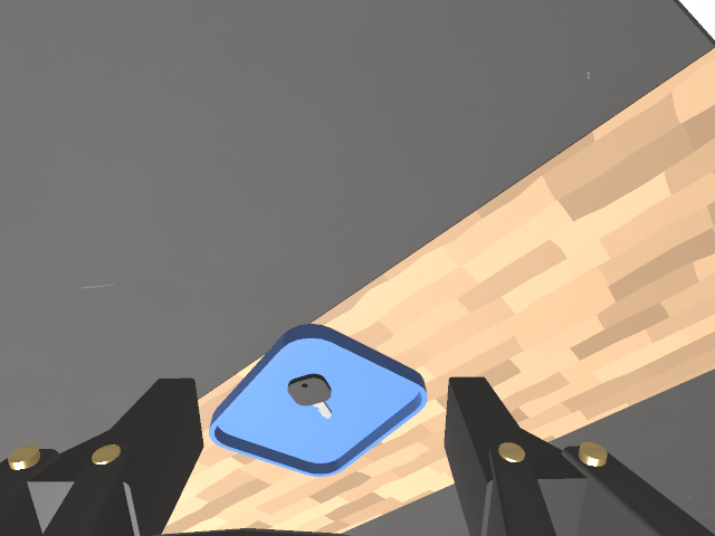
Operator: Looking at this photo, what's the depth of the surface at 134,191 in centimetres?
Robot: 19.7
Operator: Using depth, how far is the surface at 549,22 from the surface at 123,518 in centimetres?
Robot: 20.3
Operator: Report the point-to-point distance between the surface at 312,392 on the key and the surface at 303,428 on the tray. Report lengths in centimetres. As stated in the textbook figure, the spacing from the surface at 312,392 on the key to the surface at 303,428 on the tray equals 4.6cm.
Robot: 4.6
